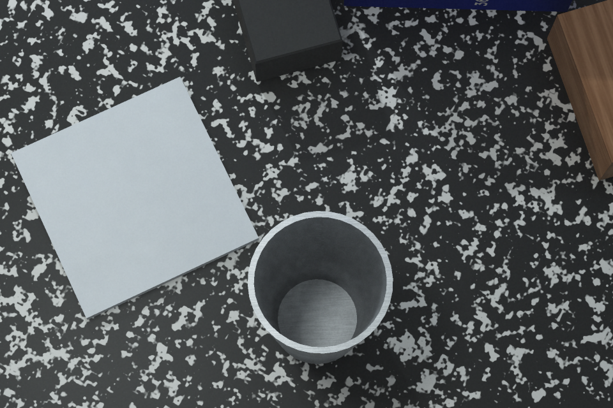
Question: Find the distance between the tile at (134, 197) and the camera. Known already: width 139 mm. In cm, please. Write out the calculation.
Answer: True size = 13.9 cm (from the question)
Opposite edges: (49, 236), (219, 157)
Size in the image = sqrt((219 - 49)^2 + (236 - 157)^2) = 187 px
Focal length ≈ 1620 px
Depth = focal length * true size / size in the image = 1620 * 13.9 / 187 = 120.4 cm
